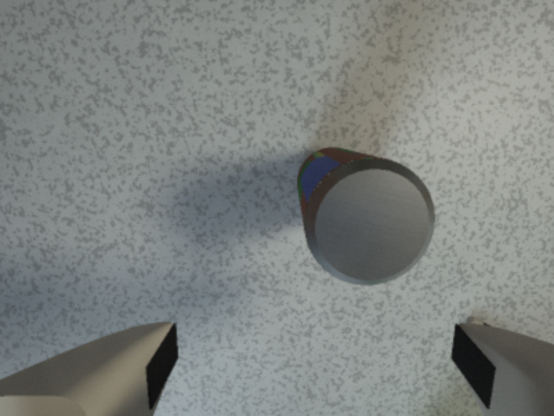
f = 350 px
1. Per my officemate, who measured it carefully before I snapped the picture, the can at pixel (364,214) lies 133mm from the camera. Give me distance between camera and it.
133mm
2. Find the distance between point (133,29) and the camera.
~249mm
